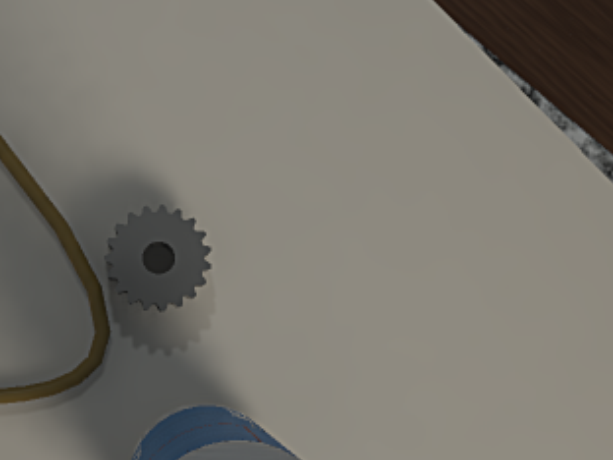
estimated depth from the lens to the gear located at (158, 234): 13 inches
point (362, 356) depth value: 14.2 inches
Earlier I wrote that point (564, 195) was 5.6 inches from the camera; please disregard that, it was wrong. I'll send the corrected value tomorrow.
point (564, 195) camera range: 15.3 inches
